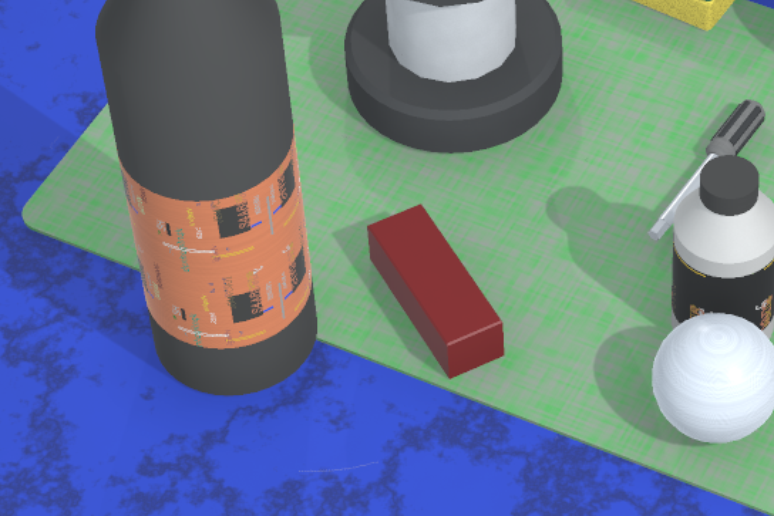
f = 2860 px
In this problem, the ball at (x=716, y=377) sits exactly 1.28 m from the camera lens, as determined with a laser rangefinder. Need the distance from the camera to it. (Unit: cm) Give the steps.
Depth ≈ 128.0 cm (from the question)
There's nothing to calculate: the depth is 128.0 cm.
